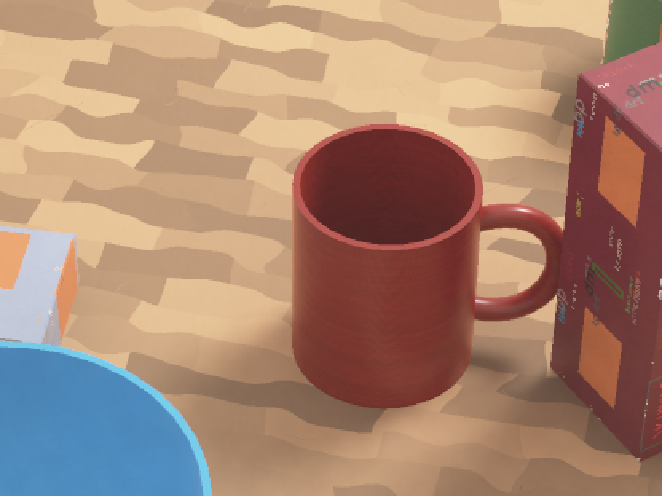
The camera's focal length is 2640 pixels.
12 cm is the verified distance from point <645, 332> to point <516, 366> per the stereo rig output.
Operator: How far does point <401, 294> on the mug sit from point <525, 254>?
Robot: 16.2 cm
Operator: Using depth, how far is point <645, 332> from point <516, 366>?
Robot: 12 cm
